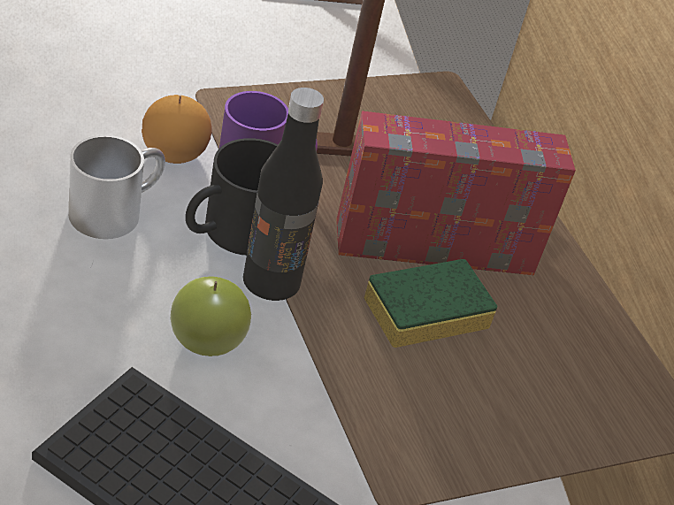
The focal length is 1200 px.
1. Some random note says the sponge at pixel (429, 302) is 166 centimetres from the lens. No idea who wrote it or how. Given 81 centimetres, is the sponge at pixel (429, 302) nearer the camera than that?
no
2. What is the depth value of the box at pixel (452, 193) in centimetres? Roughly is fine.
~122 centimetres
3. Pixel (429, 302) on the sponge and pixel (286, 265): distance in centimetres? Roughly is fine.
~15 centimetres
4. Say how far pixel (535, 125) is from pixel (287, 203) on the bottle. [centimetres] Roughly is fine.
~99 centimetres
